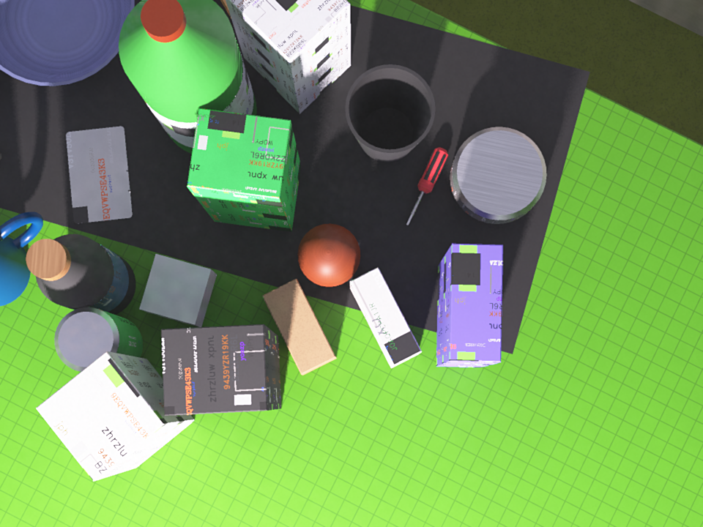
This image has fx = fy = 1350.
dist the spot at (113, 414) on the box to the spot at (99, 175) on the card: 301 mm
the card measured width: 54 mm
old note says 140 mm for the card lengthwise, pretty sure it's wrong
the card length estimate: 86 mm
